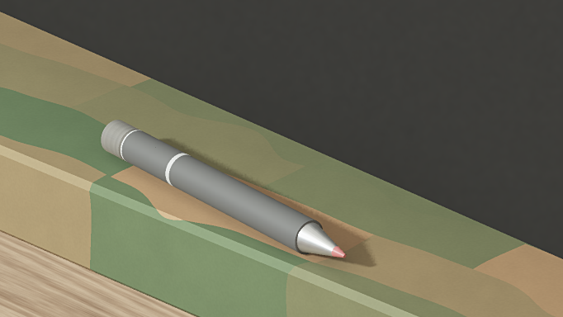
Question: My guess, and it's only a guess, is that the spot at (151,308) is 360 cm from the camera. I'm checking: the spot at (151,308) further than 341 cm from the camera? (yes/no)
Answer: No

